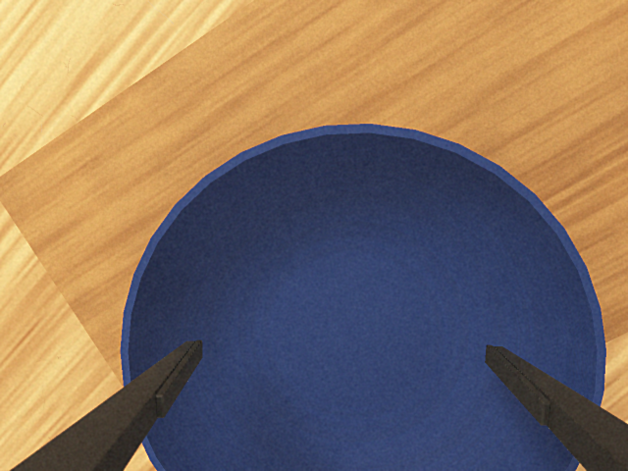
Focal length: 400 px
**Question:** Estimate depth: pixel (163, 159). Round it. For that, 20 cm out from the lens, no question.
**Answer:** 20 cm

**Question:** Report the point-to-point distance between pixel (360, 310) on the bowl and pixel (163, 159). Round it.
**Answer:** 12 cm

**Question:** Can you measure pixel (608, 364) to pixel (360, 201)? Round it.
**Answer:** 15 cm

